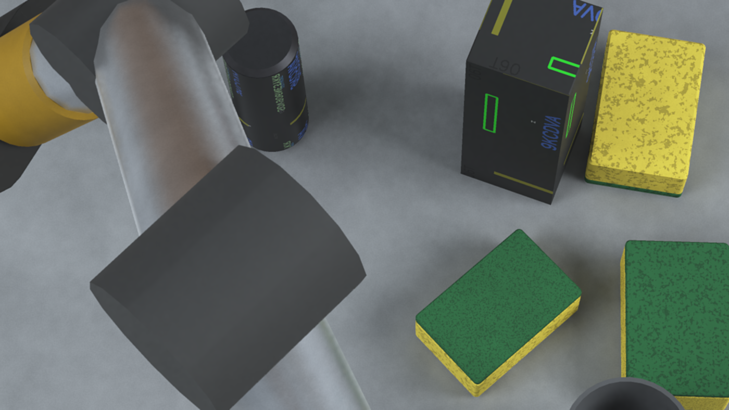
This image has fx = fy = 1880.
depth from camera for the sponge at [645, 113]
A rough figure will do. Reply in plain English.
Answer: Seen from the camera, the sponge at [645, 113] lies at a depth of 135 centimeters.
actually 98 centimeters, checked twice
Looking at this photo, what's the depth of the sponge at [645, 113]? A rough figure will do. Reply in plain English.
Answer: The z-distance from the camera to the sponge at [645, 113] is 98 centimeters.
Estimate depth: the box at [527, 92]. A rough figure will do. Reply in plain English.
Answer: The camera is separated from the box at [527, 92] by 88 centimeters.
